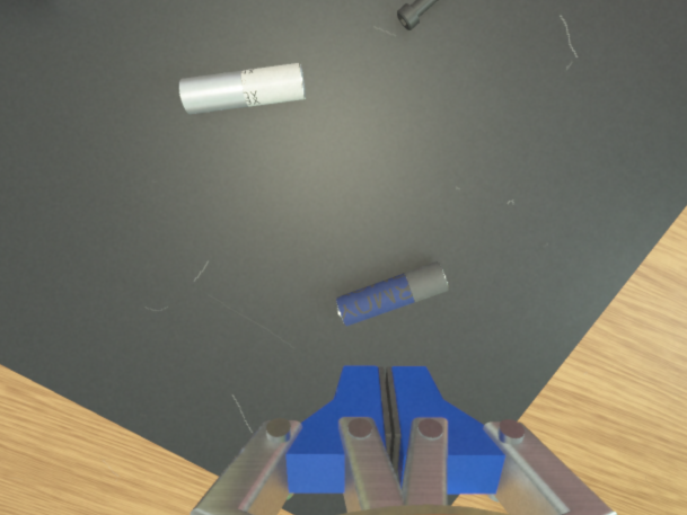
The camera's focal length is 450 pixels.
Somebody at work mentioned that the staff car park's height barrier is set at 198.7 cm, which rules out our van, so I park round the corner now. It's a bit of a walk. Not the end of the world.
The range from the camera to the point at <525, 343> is 22.3 cm.
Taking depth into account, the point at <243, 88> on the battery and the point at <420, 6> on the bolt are 7.9 cm apart.
